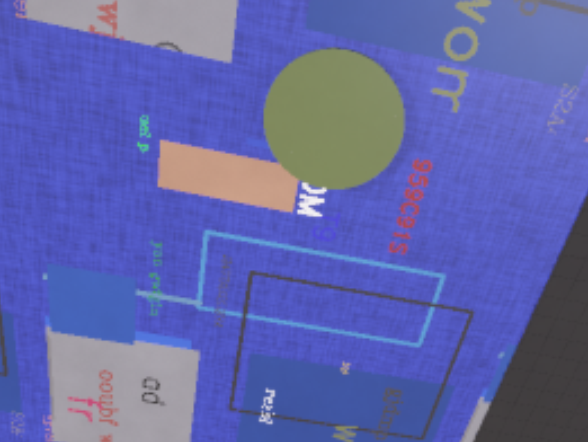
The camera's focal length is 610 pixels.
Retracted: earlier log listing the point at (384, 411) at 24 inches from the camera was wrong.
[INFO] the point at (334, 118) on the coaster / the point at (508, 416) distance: 48.4 inches
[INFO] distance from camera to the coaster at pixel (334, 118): 14.8 inches
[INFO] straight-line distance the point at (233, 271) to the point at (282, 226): 2 inches
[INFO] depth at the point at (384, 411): 19 inches
